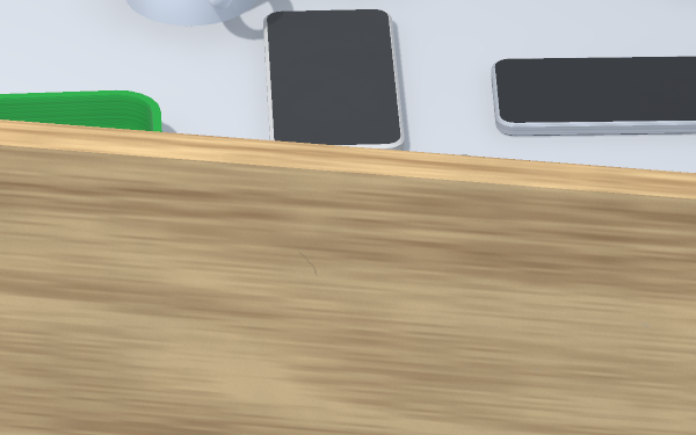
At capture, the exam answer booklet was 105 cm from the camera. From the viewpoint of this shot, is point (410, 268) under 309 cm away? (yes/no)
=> Yes
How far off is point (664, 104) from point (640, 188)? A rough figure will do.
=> About 65 cm
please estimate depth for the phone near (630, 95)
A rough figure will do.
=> About 263 cm
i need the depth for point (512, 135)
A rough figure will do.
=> About 261 cm
